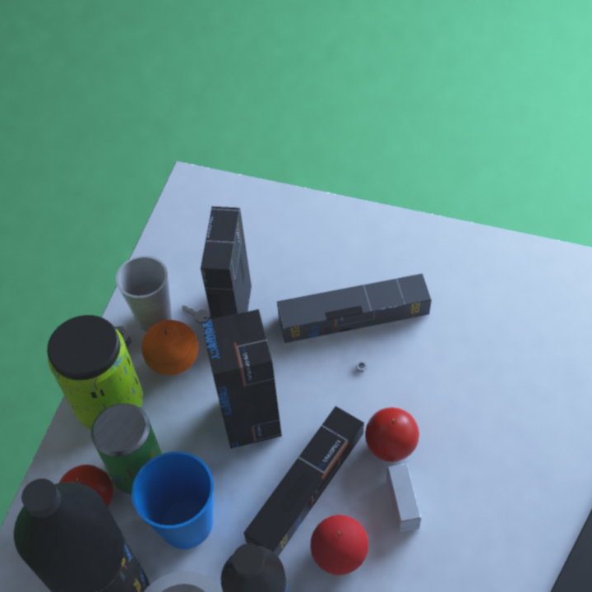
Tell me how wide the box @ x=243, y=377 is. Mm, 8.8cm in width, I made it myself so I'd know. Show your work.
Real span: about 8.8 cm (your figure)
Answer: 8.8 cm
